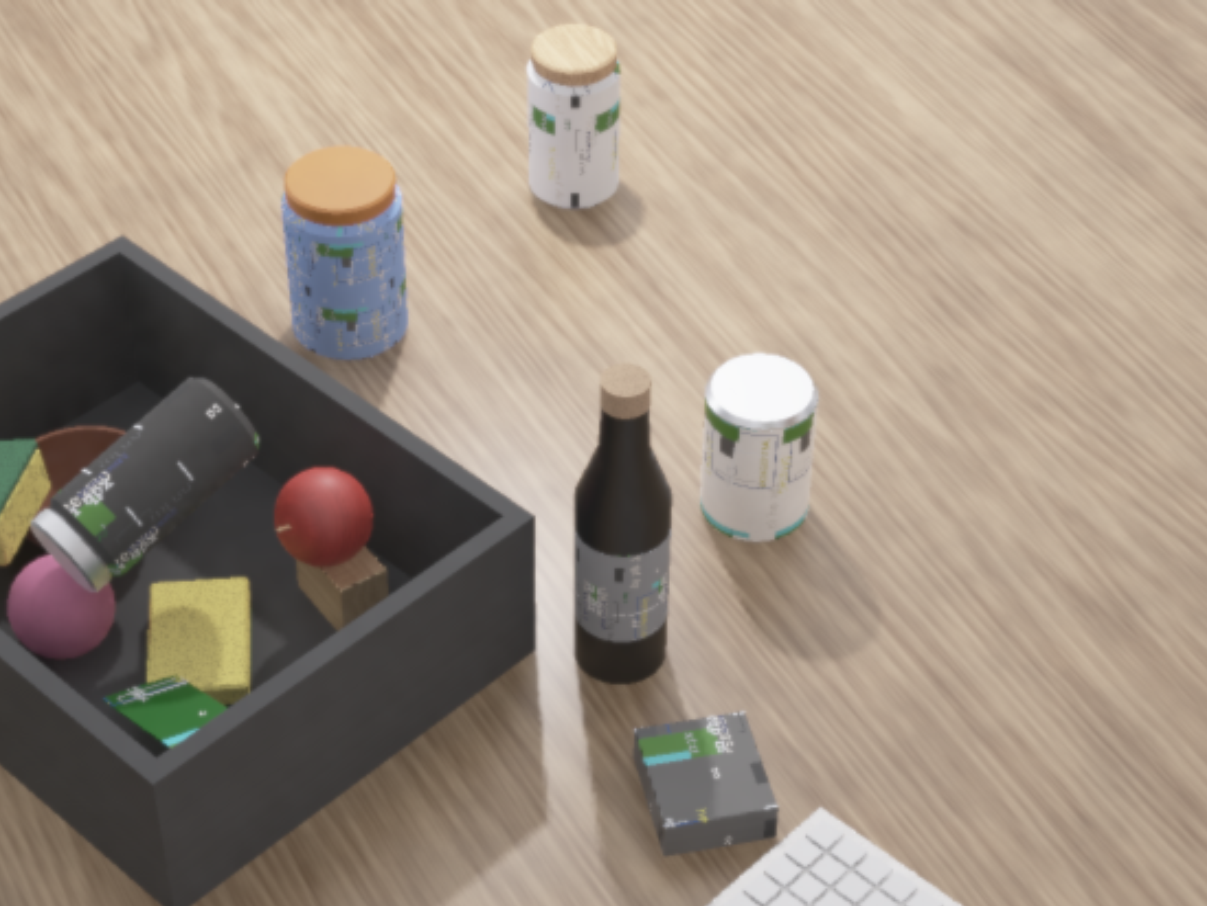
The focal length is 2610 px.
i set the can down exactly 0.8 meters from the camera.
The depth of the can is 0.8 meters.
